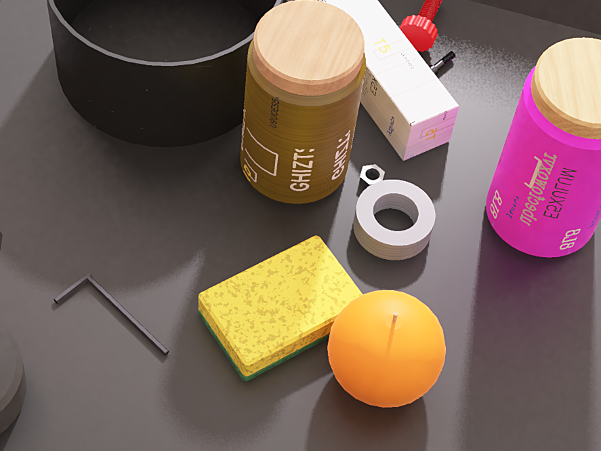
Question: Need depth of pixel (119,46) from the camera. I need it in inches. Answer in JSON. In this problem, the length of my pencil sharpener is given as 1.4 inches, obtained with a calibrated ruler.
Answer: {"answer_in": 41.3}

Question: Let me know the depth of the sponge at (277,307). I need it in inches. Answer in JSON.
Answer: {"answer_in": 35.8}

